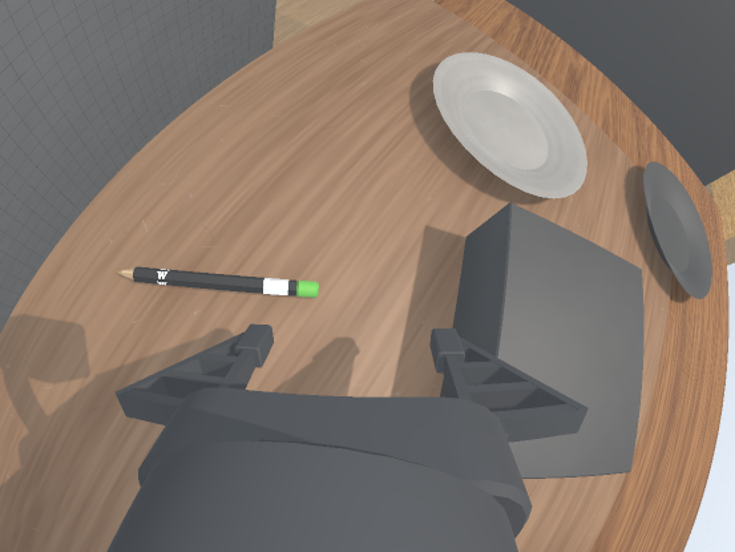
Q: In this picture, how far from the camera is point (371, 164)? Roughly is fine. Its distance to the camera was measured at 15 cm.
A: 15 cm.
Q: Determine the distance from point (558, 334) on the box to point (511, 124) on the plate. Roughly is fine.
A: 13 cm.
